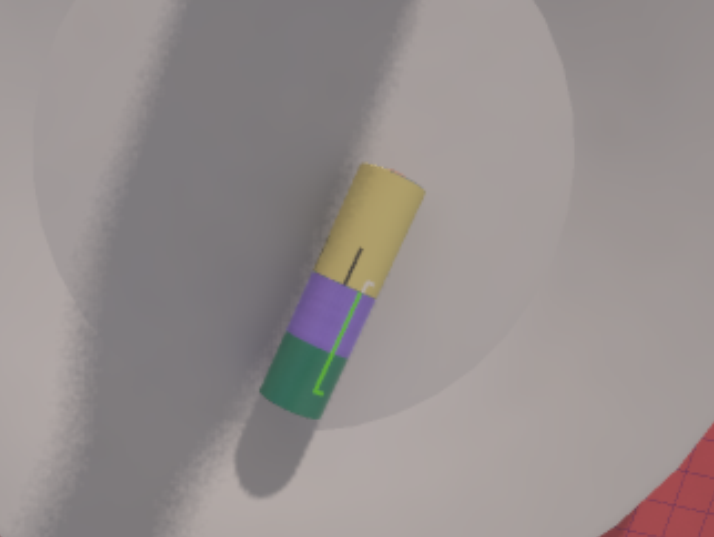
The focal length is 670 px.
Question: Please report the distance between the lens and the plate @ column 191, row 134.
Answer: About 17.9 centimetres.

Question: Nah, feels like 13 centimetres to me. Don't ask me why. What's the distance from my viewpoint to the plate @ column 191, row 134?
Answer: About 17.9 centimetres.

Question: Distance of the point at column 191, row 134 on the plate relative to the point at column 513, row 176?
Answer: About 8.7 centimetres.

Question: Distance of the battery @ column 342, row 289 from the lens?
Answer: About 16.8 centimetres.

